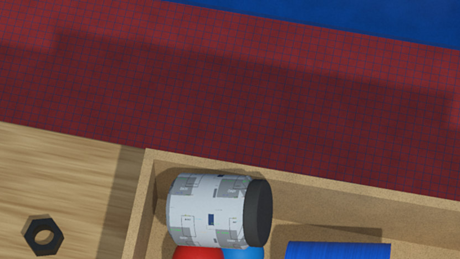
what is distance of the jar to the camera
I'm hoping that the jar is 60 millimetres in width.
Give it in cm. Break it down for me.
Real size ≈ 7.5 cm
Edges: (217, 247), (221, 175)
Size in pixels = √((221 − 217)² + (247 − 175)²) = 72 px
Focal length ≈ 1150 px
Depth = focal length × real size / size in pixels = 1150 × 7.5 / 72 = 119.8 cm
